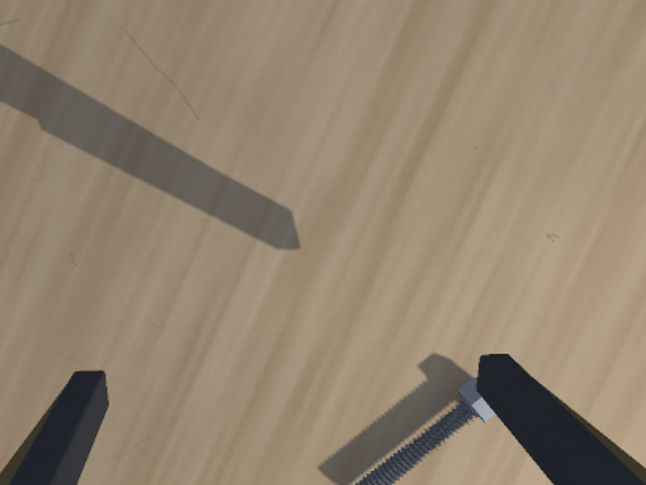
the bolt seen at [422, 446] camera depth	5 inches
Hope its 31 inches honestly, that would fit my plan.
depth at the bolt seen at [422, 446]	5 inches
